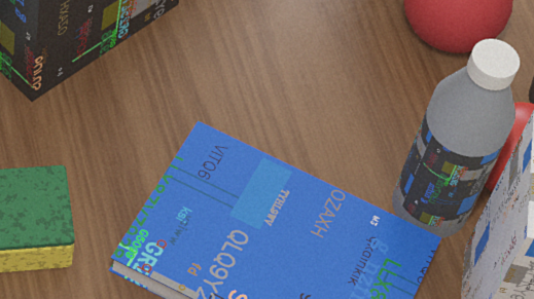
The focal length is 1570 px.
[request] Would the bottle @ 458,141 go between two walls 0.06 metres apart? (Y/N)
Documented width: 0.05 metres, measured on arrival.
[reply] Y
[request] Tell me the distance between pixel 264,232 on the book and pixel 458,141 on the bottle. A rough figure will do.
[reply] about 0.14 metres
